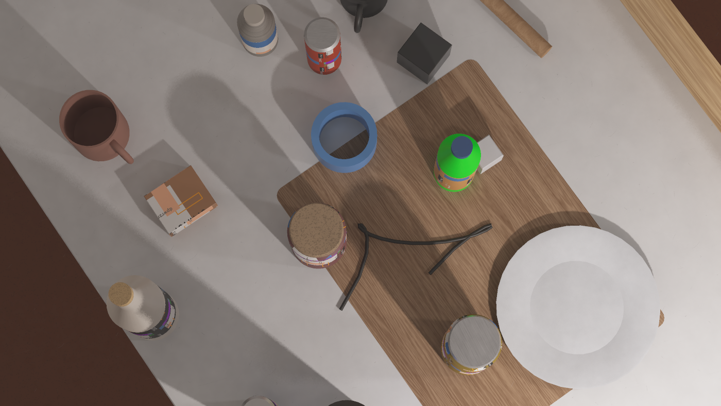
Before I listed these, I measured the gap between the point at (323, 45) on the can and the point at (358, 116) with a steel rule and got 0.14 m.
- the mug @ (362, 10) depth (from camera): 2.18 m.
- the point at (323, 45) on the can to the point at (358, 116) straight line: 0.14 m.
